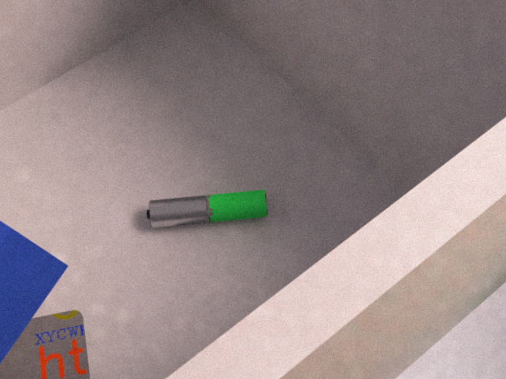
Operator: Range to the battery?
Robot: 0.279 meters
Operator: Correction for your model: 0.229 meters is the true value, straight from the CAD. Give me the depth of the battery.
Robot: 0.229 meters
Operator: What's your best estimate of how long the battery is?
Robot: 0.037 meters
